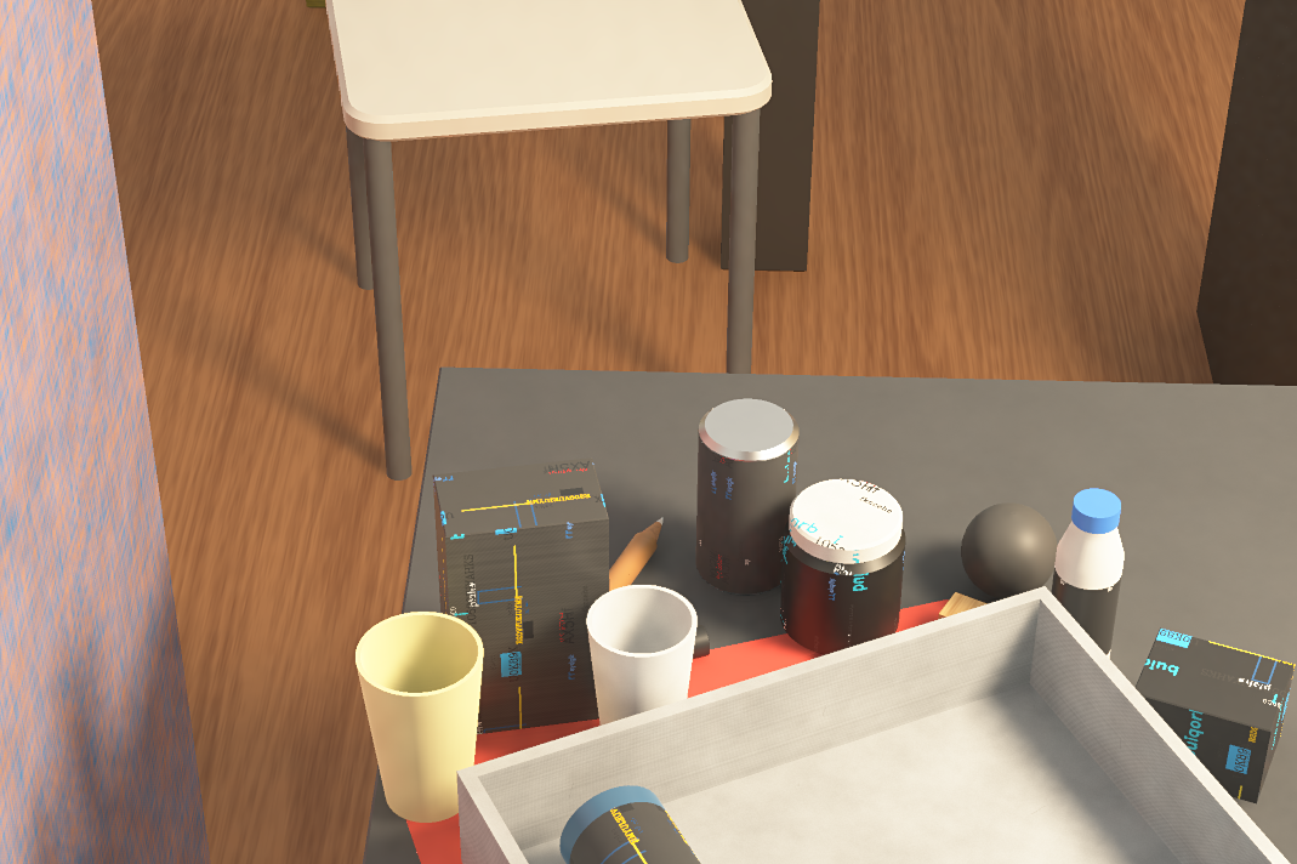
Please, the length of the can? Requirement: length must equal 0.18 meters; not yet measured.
Somewhere around 0.13 meters.
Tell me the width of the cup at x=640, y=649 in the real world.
0.06 meters wide.
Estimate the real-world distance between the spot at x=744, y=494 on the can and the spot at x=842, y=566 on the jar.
It's about 0.09 meters.
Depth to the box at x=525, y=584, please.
1.62 meters, roughly.
